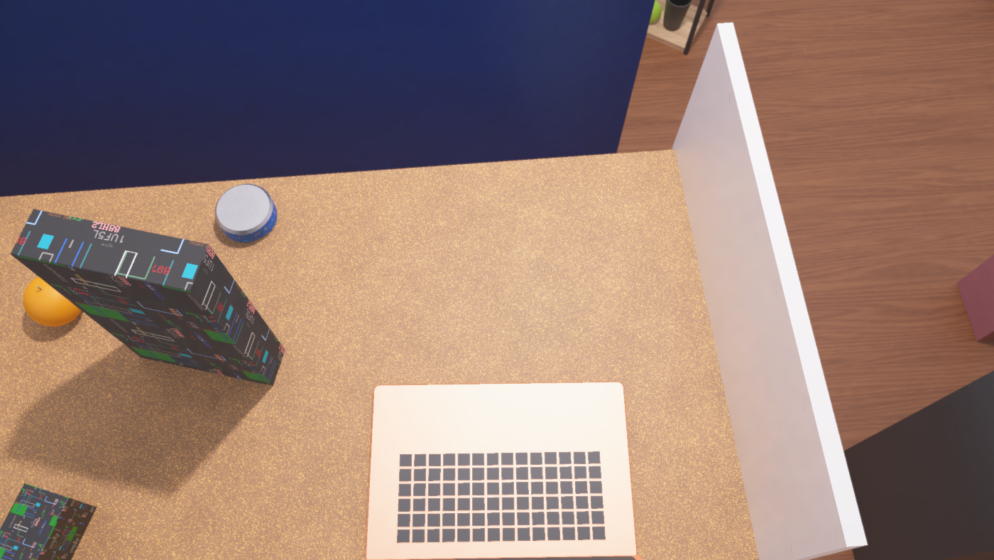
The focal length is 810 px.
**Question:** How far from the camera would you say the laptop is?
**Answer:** 105 cm.

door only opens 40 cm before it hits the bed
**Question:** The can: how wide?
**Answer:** 8 cm.

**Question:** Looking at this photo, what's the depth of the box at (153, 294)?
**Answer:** 84 cm.

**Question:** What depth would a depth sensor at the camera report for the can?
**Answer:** 118 cm.

